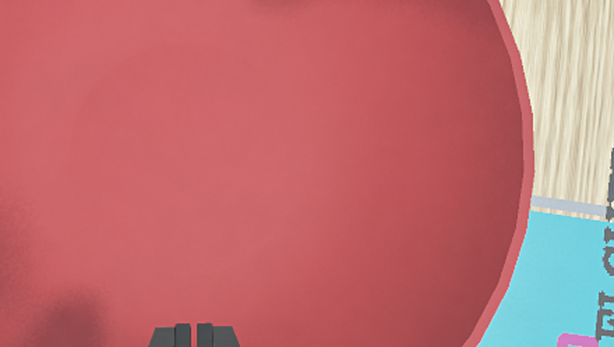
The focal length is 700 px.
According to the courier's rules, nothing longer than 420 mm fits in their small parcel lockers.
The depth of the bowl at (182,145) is 221 mm.
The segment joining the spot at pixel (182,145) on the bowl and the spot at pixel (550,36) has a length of 132 mm.
